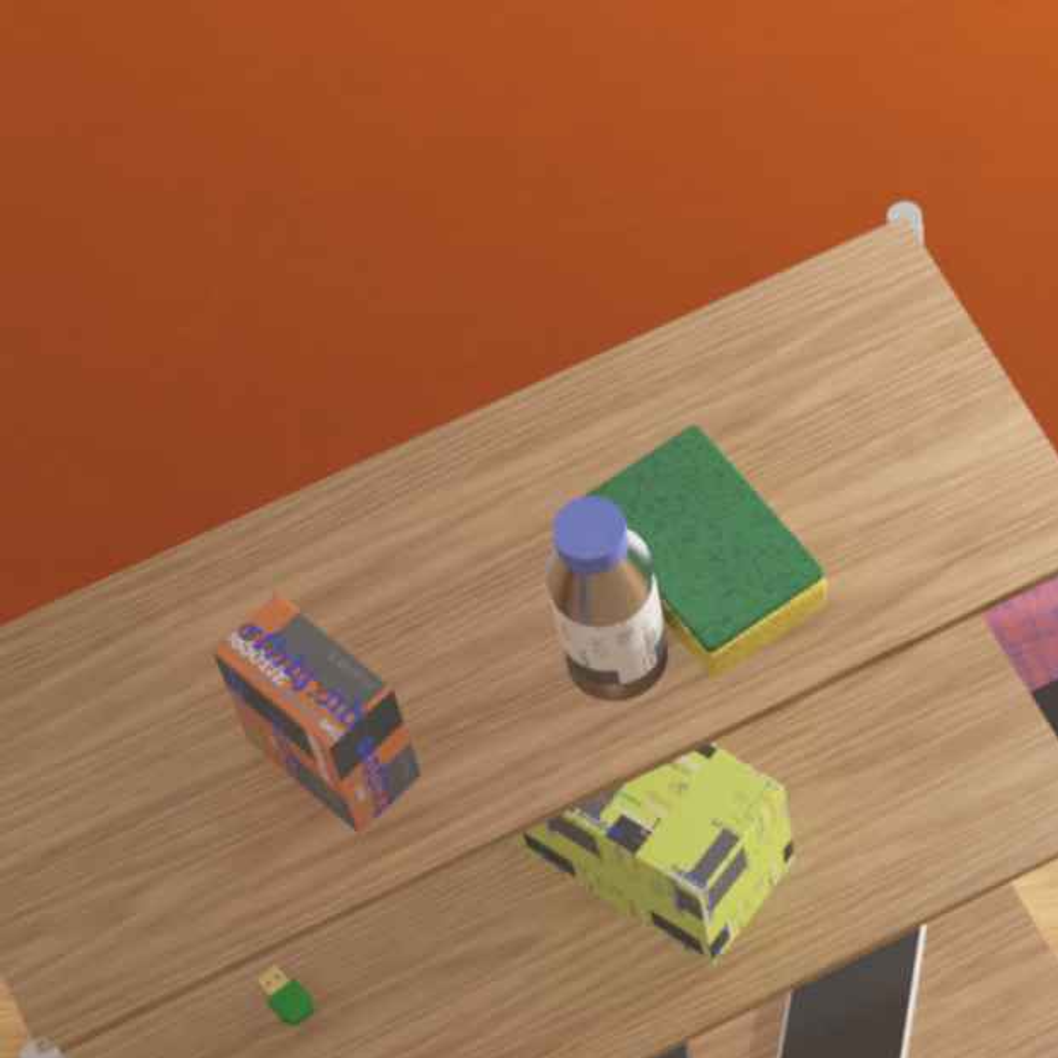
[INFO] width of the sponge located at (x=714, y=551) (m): 0.06
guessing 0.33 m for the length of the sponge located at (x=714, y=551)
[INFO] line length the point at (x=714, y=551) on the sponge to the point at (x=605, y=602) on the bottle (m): 0.09
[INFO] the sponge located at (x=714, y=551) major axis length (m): 0.1
